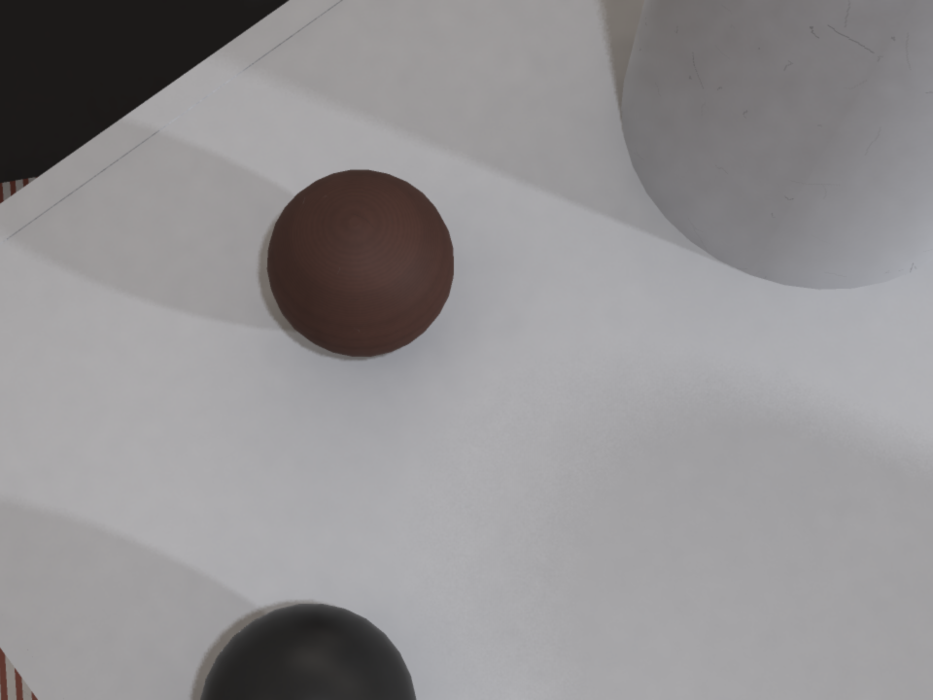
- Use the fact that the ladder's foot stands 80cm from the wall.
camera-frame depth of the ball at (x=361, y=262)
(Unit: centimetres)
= 23
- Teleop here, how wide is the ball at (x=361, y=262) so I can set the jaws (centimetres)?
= 4
